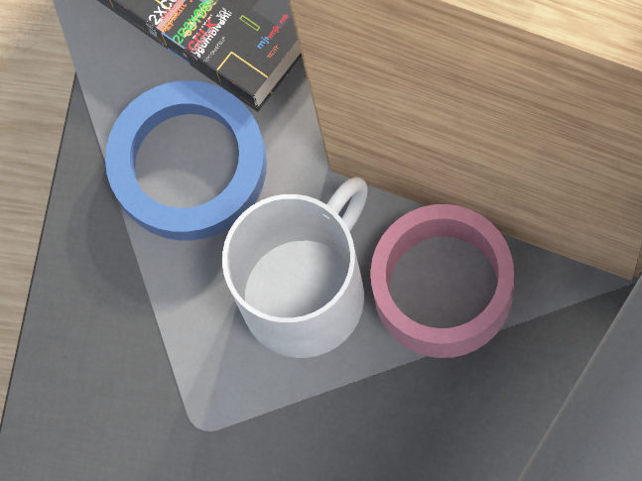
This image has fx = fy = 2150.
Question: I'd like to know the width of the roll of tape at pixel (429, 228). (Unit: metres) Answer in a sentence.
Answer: Width-wise, the roll of tape at pixel (429, 228) comes in at 0.1 meters.

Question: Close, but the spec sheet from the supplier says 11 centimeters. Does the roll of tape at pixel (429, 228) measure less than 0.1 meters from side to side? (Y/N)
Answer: N.

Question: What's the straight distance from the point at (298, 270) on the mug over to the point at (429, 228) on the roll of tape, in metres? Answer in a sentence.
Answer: The 3D distance between the point at (298, 270) on the mug and the point at (429, 228) on the roll of tape comes to 0.11 meters.

